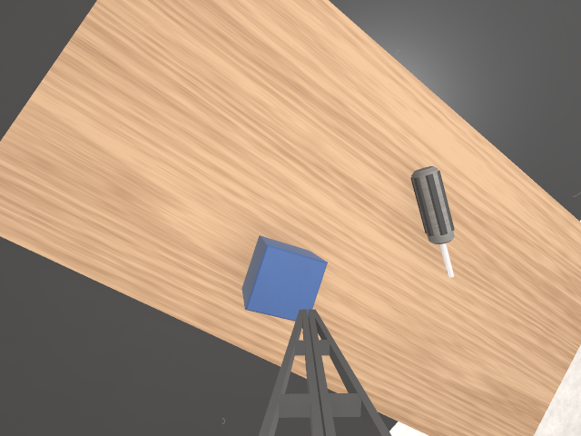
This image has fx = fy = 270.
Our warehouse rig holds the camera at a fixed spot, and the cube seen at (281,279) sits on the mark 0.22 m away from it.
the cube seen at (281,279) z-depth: 0.22 m
